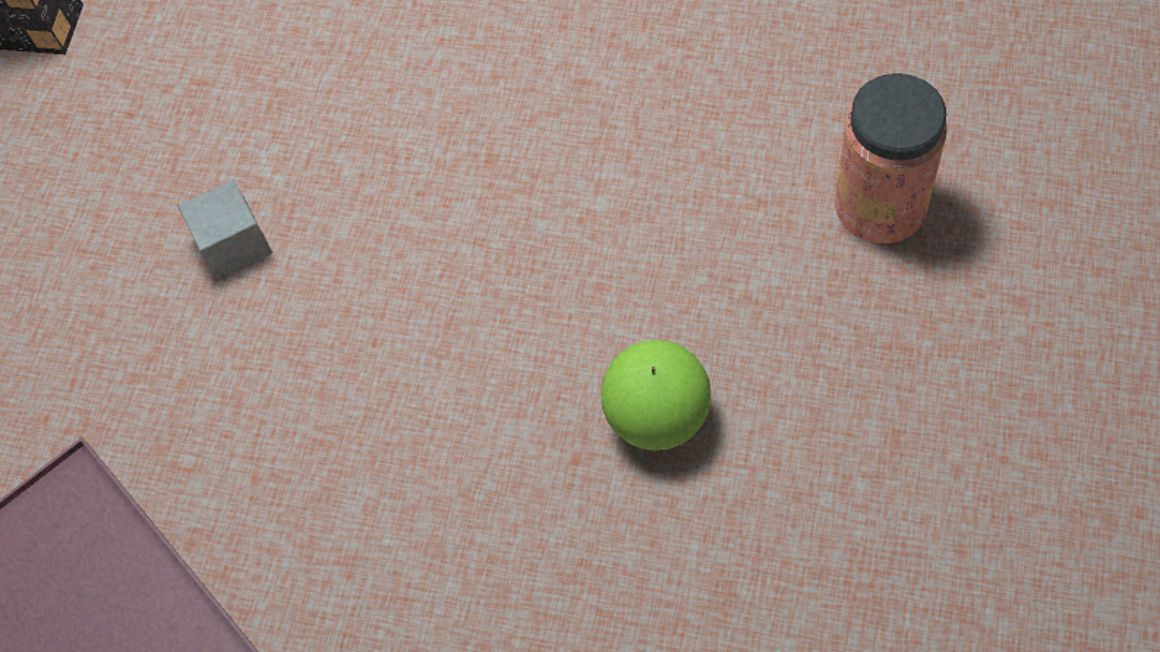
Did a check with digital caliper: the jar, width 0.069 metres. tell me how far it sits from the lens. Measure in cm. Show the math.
Real span = 6.9 cm (as stated)
Edge pixels: (842, 150), (937, 166)
Apparent span = sqrt((937 - 842)^2 + (166 - 150)^2) = 96 px
Focal length ≈ 1460 px
Distance from the camera = focal length * real span / apparent span = 1460 * 6.9 / 96 = 104.9 cm
